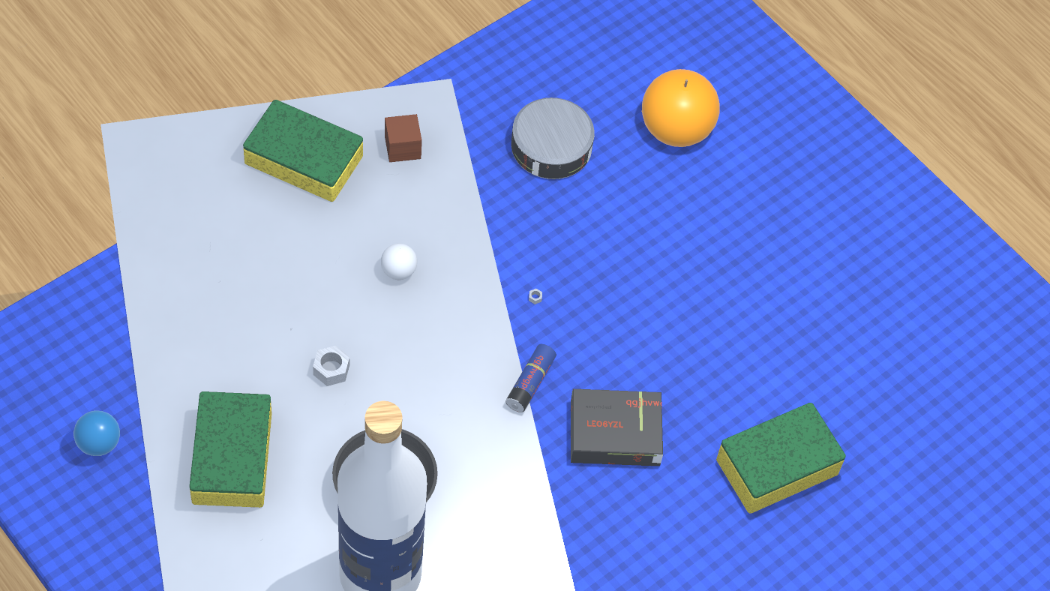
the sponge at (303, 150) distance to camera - 2.18 m
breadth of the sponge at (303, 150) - 0.07 m
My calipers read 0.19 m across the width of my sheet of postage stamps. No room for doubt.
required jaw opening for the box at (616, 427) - 0.09 m
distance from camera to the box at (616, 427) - 2.04 m
